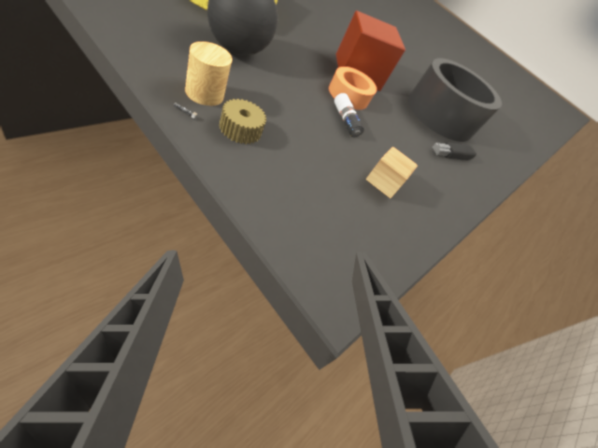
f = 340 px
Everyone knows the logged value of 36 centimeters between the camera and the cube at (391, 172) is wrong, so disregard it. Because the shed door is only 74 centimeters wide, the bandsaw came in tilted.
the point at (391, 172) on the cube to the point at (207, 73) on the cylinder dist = 16.5 centimeters
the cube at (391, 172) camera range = 28.3 centimeters
